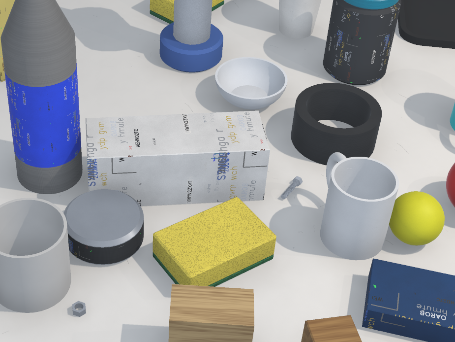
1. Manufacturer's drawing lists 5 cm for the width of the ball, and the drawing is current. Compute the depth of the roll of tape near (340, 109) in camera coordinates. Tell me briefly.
Depth: 102 cm.
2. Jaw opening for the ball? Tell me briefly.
5 cm
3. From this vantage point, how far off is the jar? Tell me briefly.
The depth is 103 cm.
